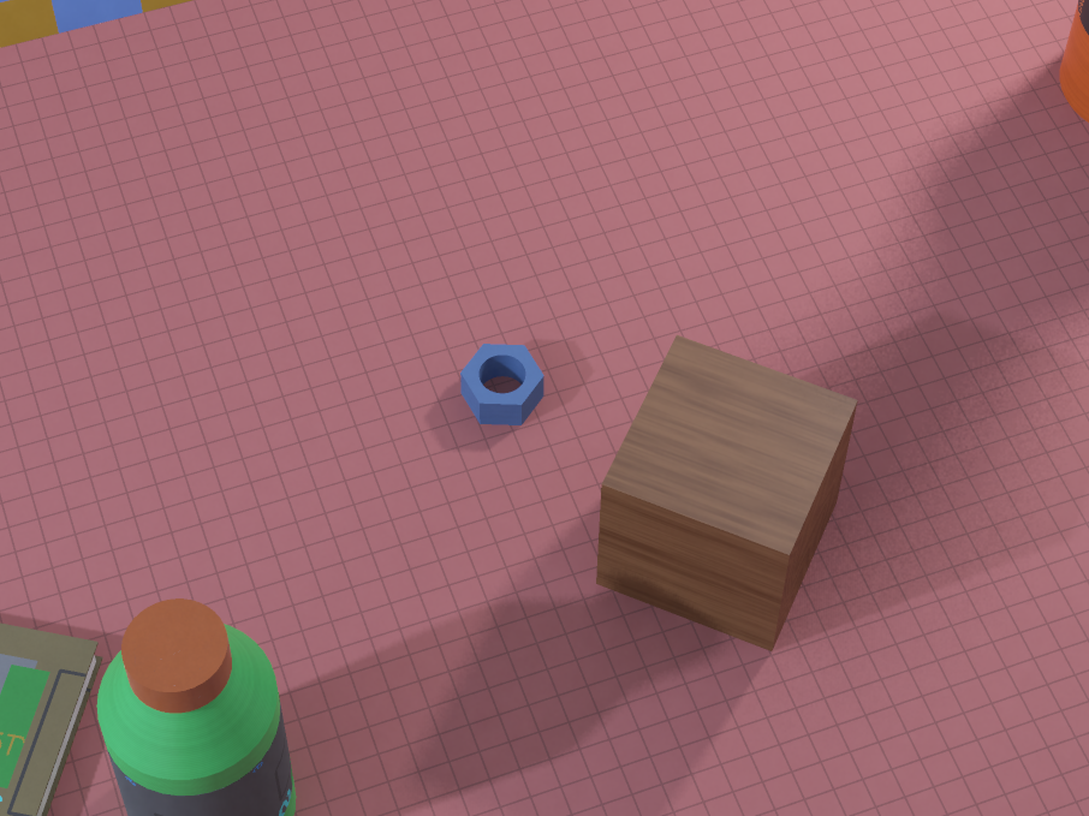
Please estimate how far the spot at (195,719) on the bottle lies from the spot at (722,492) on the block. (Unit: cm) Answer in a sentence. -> My estimate is 18.5 centimetres.
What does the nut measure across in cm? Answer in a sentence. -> It measures about 2.9 centimetres.
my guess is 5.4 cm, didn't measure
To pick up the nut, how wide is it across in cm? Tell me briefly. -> Just about 2.9 centimetres.
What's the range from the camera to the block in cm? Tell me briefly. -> 77.5 centimetres, roughly.
